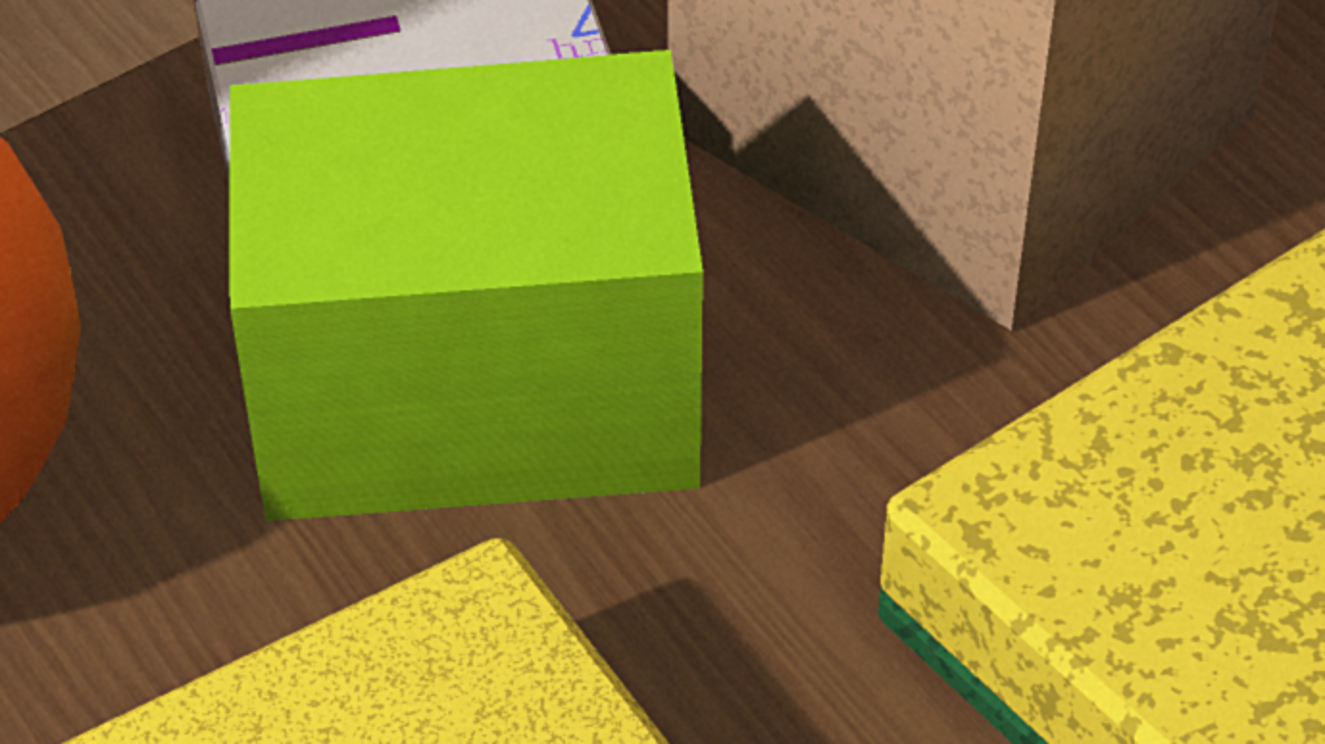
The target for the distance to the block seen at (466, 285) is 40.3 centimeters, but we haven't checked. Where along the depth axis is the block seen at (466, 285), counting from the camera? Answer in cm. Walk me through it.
Physical span ≈ 6.5 cm
Endpoints: (230, 304), (700, 268)
Apparent span = √((700 - 230)² + (304 - 268)²) = 471 px
Focal length ≈ 2920 px
Distance from the camera = focal length × physical span / apparent span = 2920 × 6.5 / 471 = 40.3 cm
